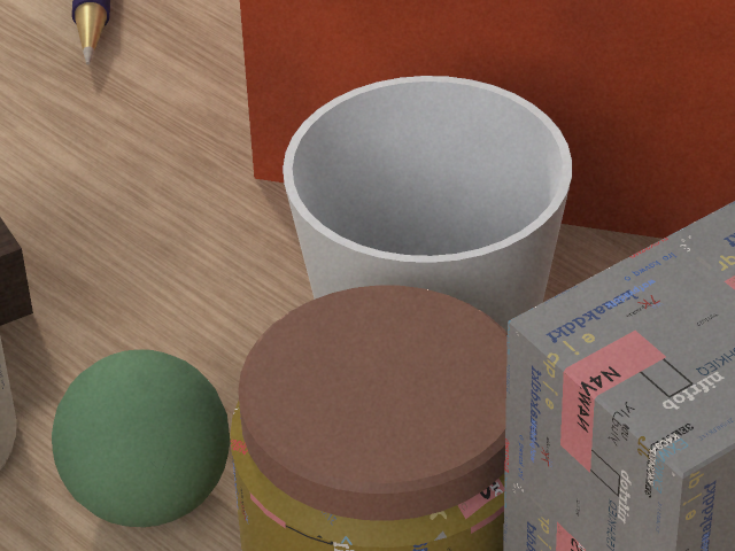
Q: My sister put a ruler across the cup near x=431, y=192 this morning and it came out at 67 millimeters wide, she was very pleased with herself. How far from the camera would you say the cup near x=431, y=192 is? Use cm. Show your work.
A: Actual size ≈ 6.7 cm (your figure)
Endpoints: (283, 170), (560, 218)
Size in pixels = √((560 - 283)² + (218 - 170)²) = 281 px
Focal length ≈ 2280 px
Distance = focal length × actual size / size in pixels = 2280 × 6.7 / 281 = 54.4 cm
